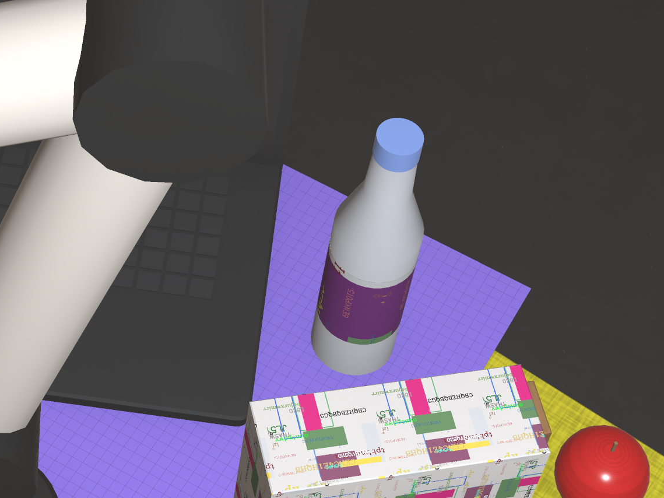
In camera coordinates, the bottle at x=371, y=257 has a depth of 123.4cm.
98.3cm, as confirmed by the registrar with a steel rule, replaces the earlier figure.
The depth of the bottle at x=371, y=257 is 98.3cm.
